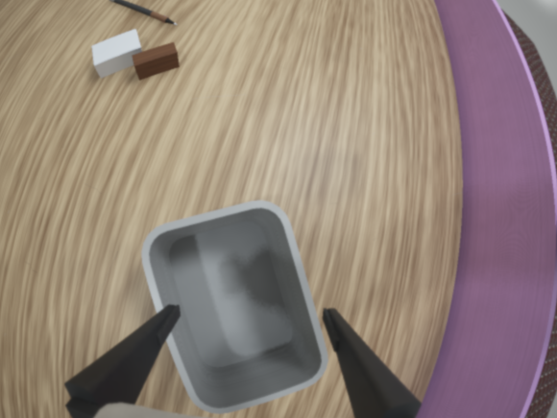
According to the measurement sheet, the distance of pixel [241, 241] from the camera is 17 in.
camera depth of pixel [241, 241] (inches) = 17
